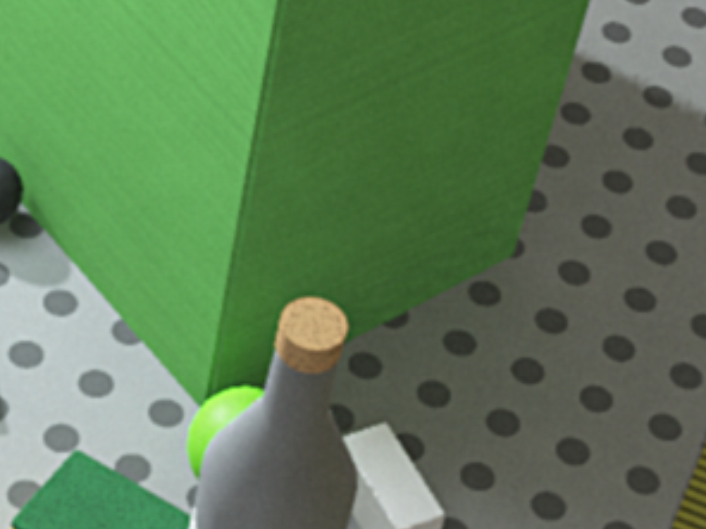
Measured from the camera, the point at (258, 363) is 1.49m away.
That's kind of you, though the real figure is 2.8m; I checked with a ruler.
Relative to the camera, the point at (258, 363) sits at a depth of 2.8m.
